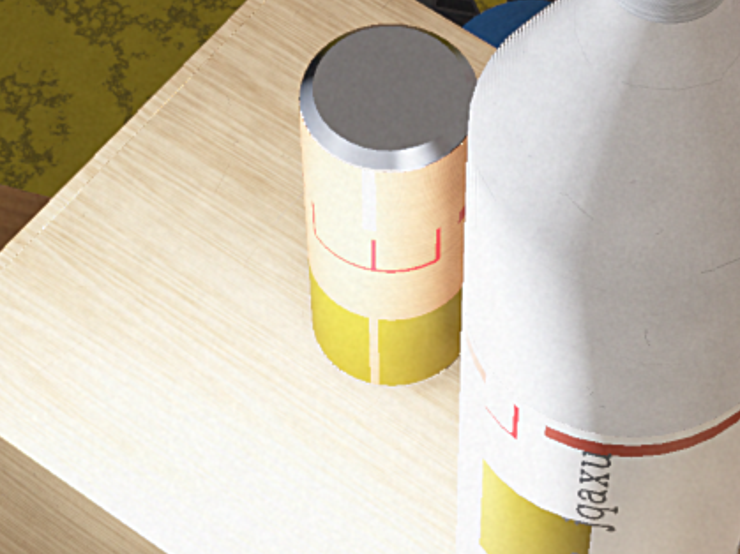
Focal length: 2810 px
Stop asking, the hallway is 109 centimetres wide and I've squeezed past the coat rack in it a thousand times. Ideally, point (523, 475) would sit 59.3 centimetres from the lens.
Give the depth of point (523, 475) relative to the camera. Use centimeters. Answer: Maybe 77.2 centimetres.
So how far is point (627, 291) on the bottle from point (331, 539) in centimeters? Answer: Close to 24.4 centimetres.
